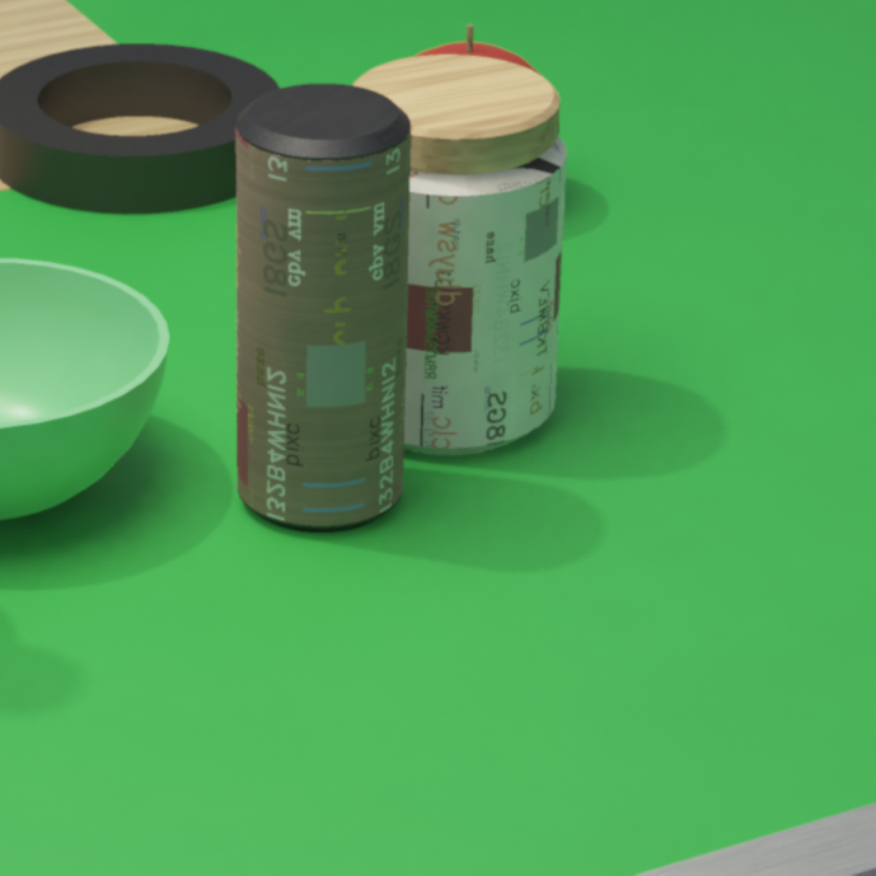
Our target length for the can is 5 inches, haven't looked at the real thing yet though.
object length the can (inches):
6
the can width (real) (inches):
2
